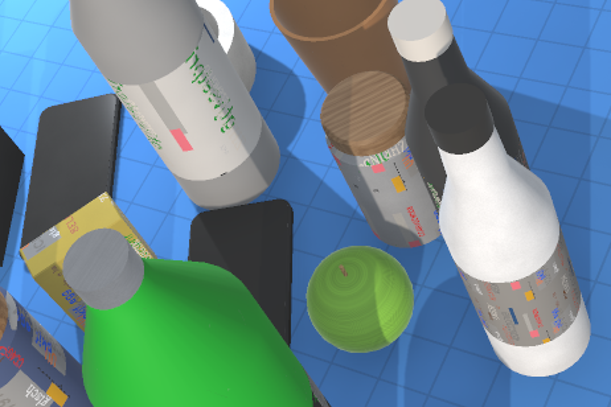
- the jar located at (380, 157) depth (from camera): 778 millimetres.
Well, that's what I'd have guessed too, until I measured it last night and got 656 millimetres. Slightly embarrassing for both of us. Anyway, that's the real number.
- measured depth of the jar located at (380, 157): 656 millimetres.
